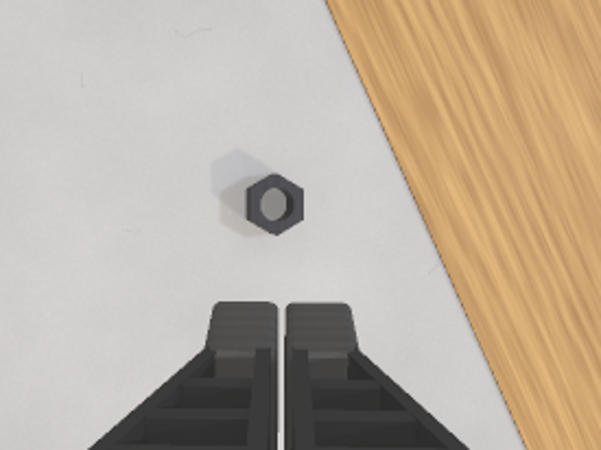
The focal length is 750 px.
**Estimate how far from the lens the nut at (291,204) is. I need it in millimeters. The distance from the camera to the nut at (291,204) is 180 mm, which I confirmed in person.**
180 mm

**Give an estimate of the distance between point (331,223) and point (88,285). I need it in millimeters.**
61 mm

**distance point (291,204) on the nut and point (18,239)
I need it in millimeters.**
64 mm

